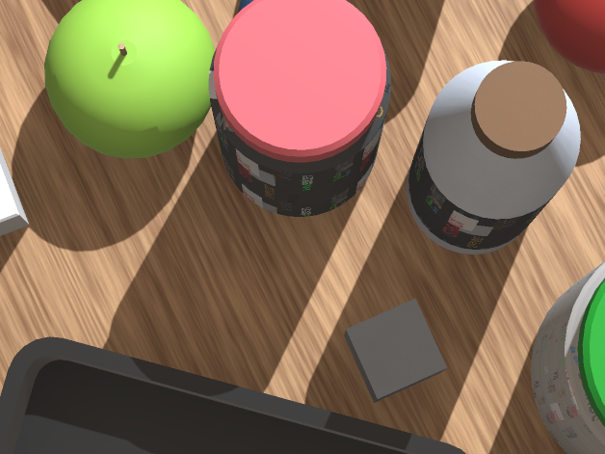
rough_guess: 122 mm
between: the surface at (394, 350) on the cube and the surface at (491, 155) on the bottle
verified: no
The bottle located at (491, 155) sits 595 mm from the camera.
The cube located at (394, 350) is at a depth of 695 mm.
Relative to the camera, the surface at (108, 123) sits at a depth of 685 mm.
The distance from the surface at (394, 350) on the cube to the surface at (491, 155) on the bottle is 126 mm.
